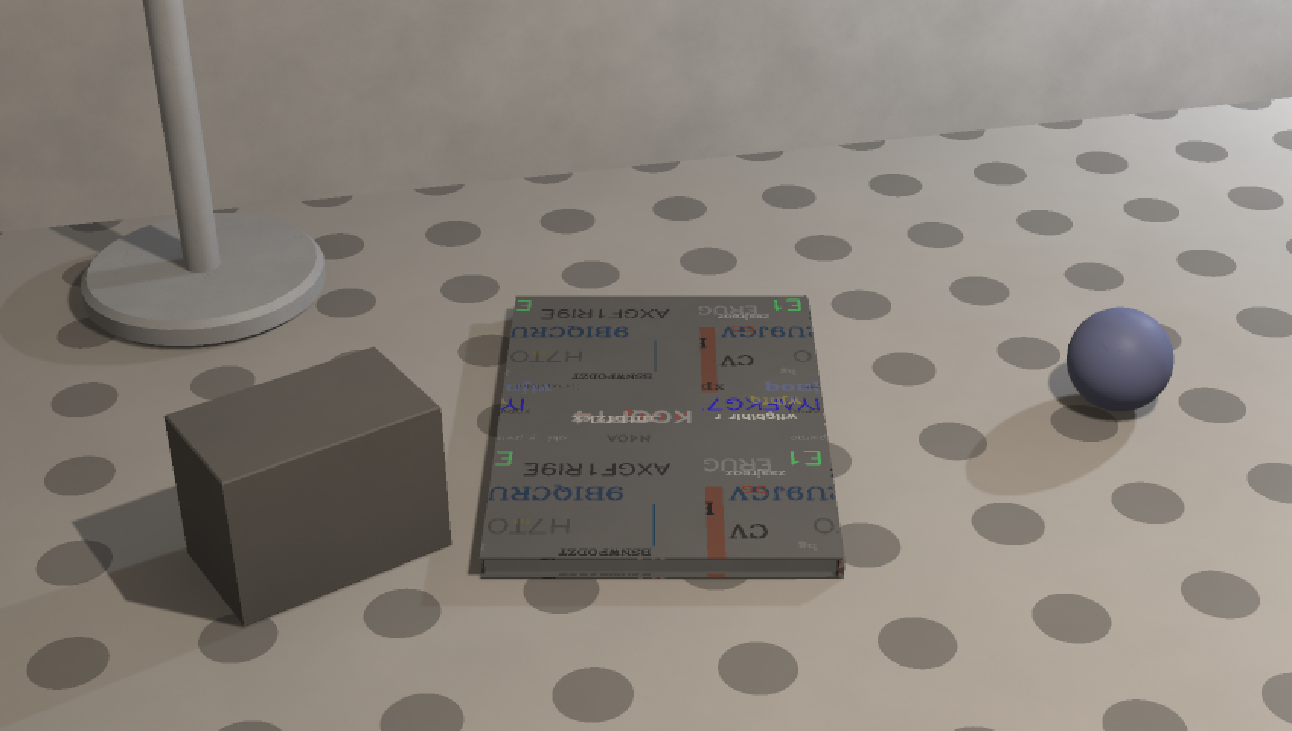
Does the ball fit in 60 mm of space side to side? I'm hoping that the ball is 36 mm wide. yep
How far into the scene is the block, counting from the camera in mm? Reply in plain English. Estimated at 626 mm.
